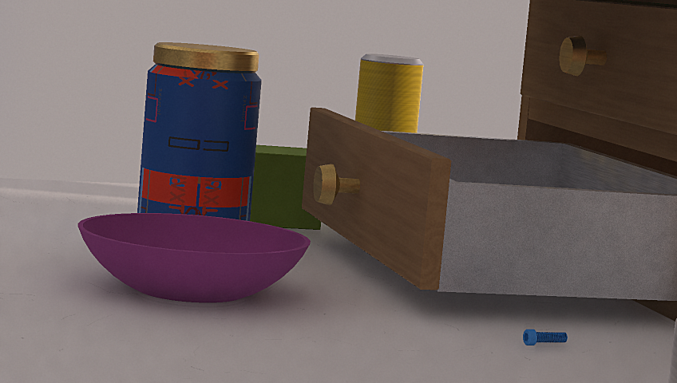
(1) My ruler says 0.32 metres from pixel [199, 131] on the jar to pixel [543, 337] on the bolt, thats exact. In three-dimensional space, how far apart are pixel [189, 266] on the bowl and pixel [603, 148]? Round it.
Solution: Straight line: 0.51 metres.
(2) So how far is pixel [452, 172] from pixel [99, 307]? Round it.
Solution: It comes to 0.42 metres.
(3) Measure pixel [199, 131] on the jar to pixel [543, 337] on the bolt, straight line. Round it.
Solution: Based on your figure, 0.32 metres.
